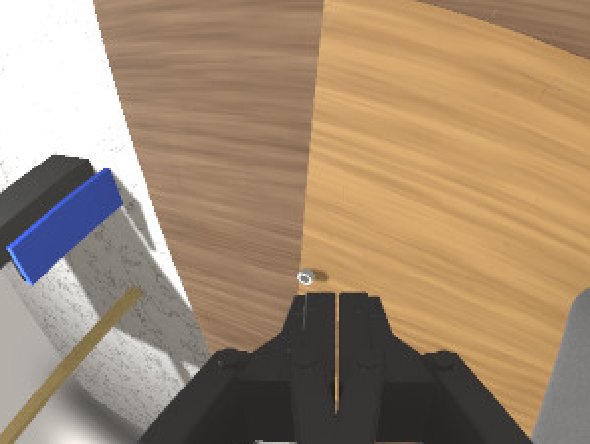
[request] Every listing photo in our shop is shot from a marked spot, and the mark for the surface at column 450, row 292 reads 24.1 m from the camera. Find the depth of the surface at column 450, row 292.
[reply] It looks closer to 24.1 centimetres, so I'd double-check that 24.1 m.
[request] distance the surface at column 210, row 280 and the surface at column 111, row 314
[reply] 231.6 centimetres.
